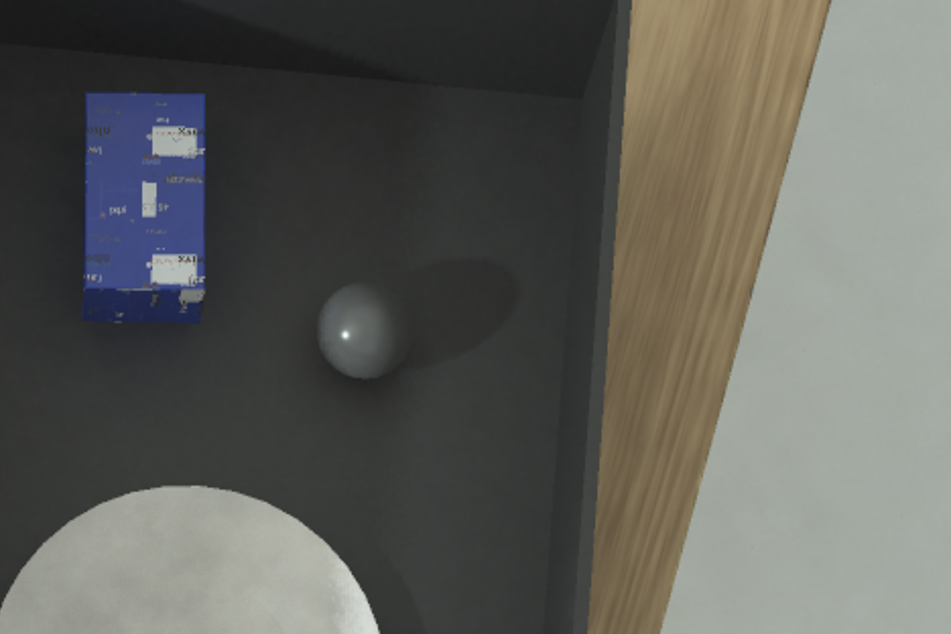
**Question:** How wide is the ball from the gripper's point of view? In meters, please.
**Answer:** 0.05 m

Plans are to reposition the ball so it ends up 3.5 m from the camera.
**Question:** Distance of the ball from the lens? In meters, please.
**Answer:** 3.42 m

